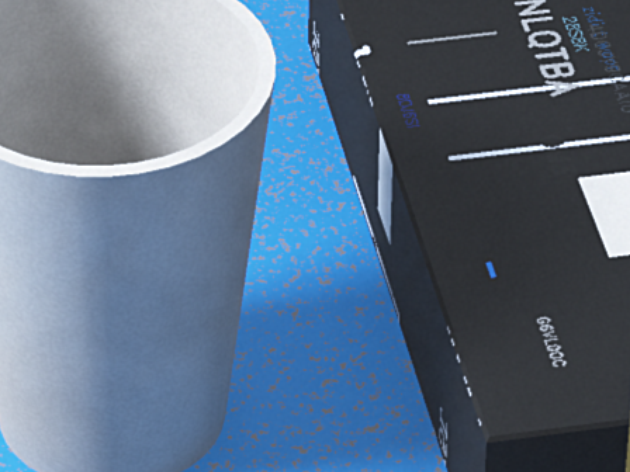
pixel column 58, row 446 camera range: 30.4 inches
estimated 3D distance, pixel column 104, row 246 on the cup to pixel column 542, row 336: 3.6 inches
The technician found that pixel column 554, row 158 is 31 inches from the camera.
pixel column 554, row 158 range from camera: 31 inches
